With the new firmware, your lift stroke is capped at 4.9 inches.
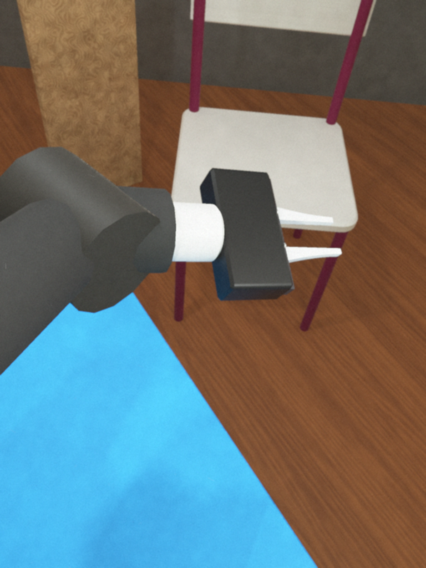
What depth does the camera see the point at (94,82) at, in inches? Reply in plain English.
The depth of the point at (94,82) is 58.9 inches.
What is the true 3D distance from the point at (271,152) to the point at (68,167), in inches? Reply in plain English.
Taking depth into account, the point at (271,152) and the point at (68,167) are 39.5 inches apart.
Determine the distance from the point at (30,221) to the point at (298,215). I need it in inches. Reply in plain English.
Going straight from the point at (30,221) to the point at (298,215) covers 10 inches.
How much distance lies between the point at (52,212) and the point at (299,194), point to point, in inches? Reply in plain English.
The segment joining the point at (52,212) and the point at (299,194) has a length of 37.5 inches.
